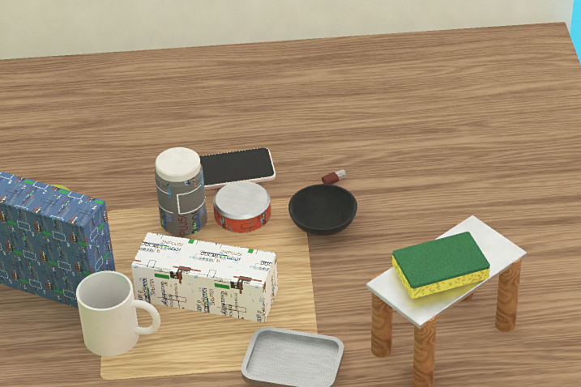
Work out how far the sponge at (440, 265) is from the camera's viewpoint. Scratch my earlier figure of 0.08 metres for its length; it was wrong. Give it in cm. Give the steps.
True size ~ 11.4 cm
Opposite edges: (398, 275), (482, 253)
Size in pixels = sqrt((482 - 398)**2 + (275 - 253)**2) = 87 px
Focal length ~ 1530 px
Distance = focal length * true size / size in pixels = 1530 * 11.4 / 87 = 200.5 cm
